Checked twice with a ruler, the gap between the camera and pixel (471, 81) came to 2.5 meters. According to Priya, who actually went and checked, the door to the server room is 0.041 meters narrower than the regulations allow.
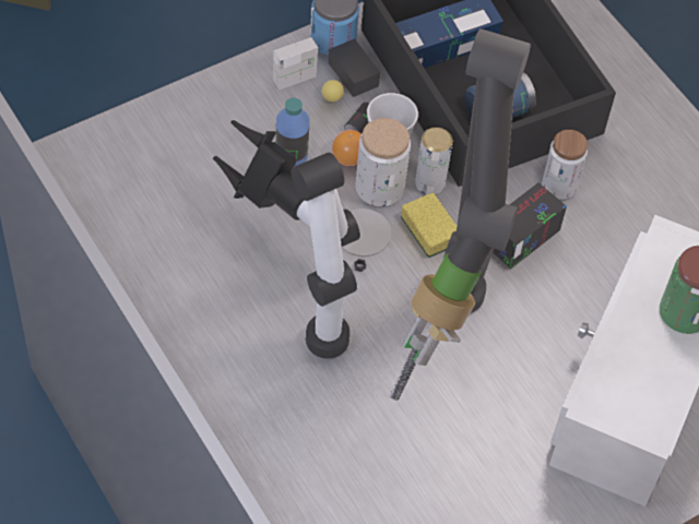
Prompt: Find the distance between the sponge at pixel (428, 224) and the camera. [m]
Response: 2.32 m

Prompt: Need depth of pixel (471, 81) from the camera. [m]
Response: 2.5 m

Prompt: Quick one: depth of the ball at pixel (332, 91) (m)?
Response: 2.44 m

